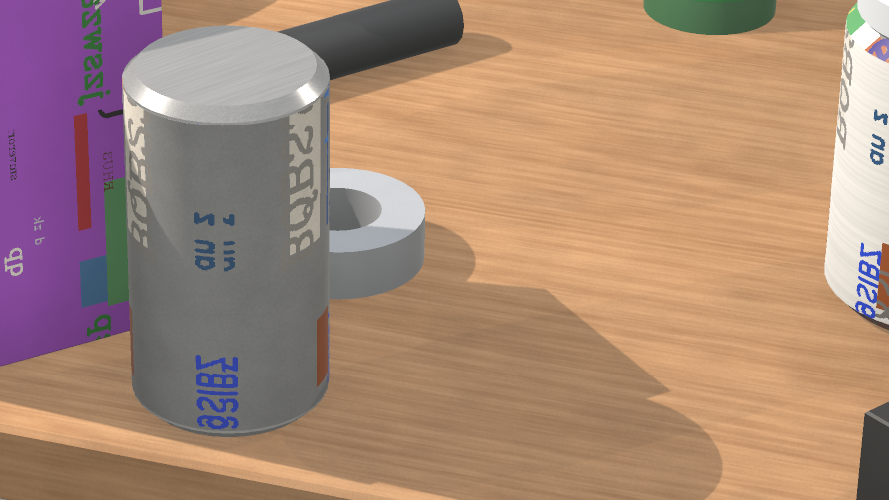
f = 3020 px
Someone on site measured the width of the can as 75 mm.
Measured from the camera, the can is 1100 mm away.
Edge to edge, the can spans 75 mm.
